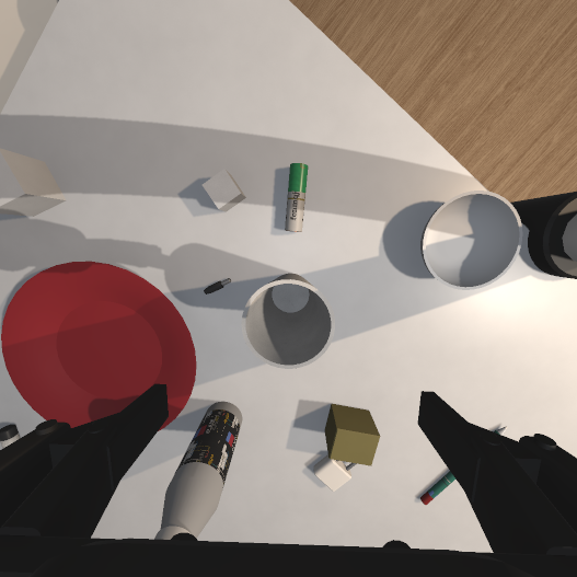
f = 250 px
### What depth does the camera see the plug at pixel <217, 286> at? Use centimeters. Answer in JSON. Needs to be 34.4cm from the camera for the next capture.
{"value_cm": 27.8}

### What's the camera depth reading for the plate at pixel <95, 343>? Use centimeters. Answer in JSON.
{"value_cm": 30}

